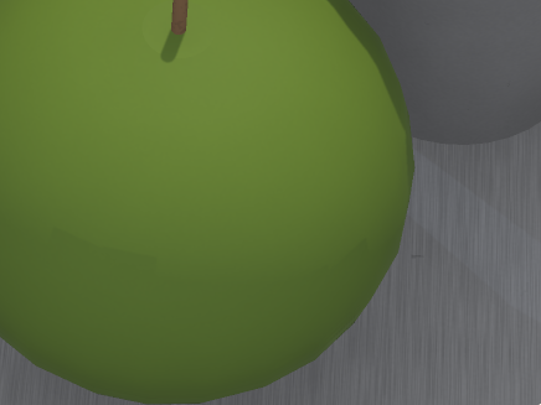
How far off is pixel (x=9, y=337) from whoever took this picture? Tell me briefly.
Somewhere near 62.9 centimeters.
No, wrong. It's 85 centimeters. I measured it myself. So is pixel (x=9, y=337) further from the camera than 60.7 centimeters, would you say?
Yes.
